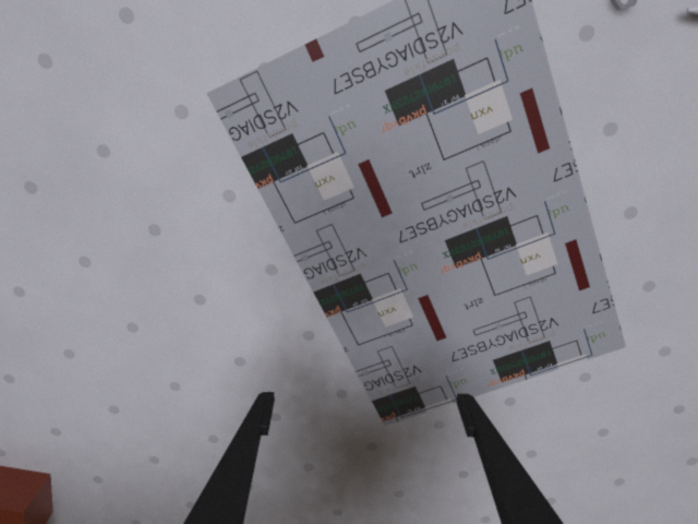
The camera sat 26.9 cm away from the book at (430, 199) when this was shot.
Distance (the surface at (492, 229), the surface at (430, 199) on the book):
3.8 cm.
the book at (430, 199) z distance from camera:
26.9 cm.
